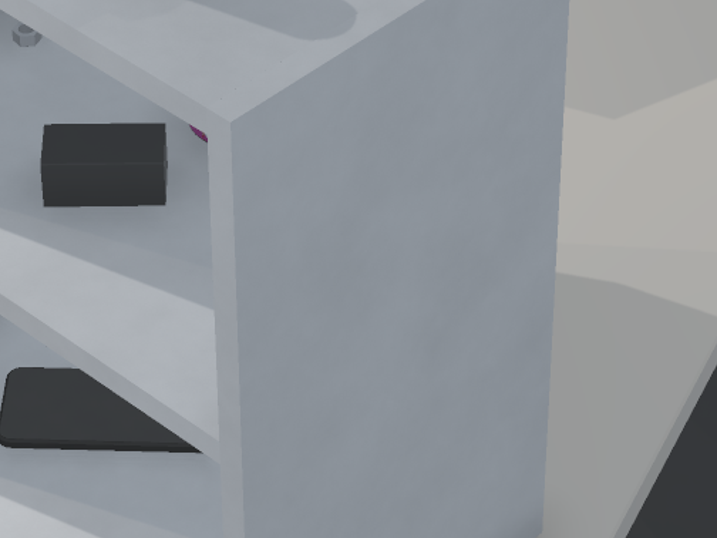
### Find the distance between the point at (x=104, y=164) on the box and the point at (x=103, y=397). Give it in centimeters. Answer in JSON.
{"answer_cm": 27}

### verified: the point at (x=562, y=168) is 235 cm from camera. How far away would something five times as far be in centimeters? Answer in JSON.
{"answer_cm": 1175}

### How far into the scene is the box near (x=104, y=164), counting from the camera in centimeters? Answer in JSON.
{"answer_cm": 190}

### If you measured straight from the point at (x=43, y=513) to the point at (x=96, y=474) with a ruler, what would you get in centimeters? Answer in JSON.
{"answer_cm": 5}

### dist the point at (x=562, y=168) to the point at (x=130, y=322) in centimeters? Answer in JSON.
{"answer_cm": 59}

